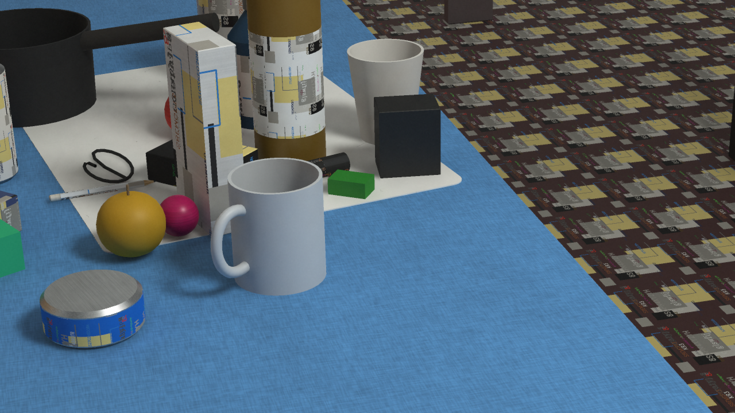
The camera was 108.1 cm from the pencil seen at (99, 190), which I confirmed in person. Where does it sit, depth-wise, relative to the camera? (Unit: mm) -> 1081 mm
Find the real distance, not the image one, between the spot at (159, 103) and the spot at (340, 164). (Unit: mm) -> 246 mm
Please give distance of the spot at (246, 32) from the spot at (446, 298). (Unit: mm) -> 365 mm
